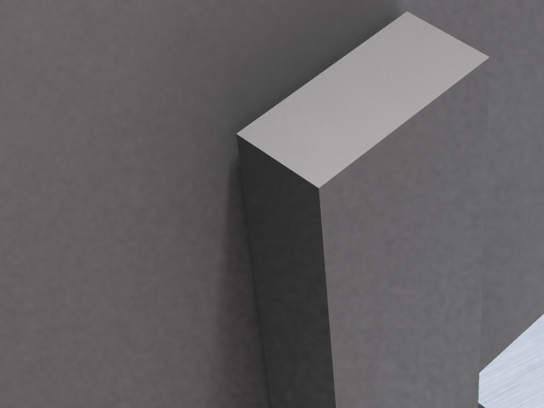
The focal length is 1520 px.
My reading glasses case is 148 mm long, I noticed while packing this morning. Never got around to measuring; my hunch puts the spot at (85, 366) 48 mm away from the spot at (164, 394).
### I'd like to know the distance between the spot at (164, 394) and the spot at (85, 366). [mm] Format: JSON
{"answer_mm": 34}

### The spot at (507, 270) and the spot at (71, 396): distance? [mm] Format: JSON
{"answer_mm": 178}

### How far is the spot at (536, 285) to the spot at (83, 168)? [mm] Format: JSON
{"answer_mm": 228}

